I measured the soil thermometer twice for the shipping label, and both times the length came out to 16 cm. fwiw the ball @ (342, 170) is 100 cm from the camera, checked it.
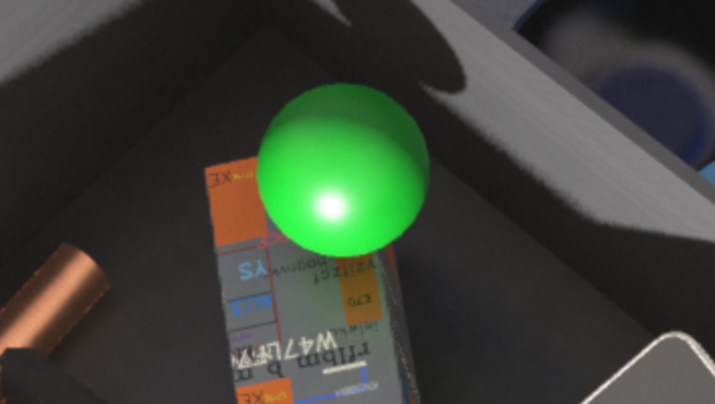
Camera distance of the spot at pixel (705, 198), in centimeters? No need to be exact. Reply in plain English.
96 cm.
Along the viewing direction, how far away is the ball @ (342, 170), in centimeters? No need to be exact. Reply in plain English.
The answer is 100 cm.
